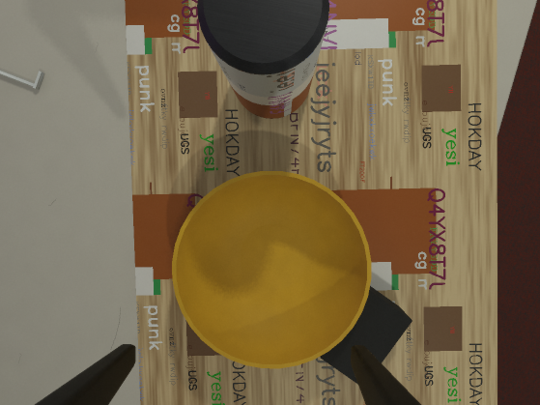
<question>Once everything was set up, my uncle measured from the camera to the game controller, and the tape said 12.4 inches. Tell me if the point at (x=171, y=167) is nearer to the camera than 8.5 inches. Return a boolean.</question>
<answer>false</answer>
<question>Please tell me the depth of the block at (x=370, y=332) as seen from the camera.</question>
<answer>Close to 10.2 inches.</answer>
